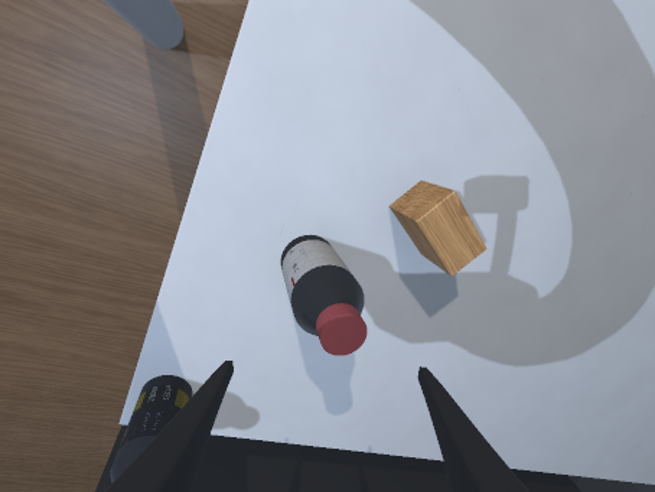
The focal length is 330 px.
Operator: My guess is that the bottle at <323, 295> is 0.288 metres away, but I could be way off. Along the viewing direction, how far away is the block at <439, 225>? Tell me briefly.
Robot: The depth is 0.266 metres.
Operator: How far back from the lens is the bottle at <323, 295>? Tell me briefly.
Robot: It's roughly 0.213 metres from the lens.
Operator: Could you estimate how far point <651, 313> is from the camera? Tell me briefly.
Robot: 0.458 metres or so.
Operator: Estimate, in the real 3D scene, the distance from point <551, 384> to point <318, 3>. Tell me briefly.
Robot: About 0.535 metres.
